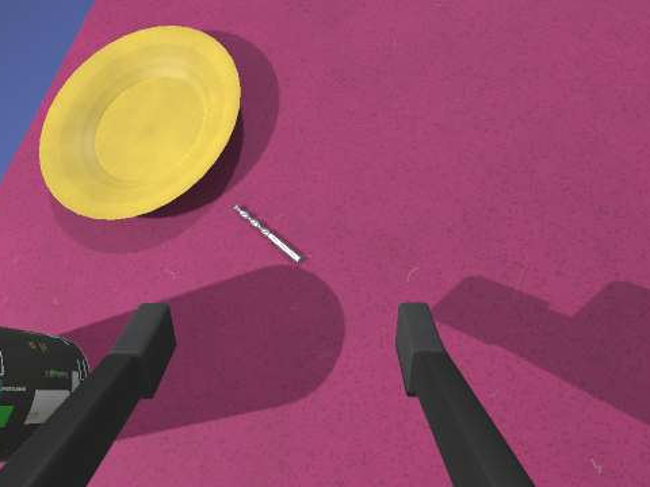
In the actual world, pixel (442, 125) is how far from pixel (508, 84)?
Around 44 mm
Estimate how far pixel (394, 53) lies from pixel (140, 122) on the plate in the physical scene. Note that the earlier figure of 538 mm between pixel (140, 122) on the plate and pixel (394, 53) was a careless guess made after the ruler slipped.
Around 176 mm
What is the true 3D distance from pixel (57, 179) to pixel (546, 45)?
Around 312 mm
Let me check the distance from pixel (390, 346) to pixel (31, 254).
Around 241 mm
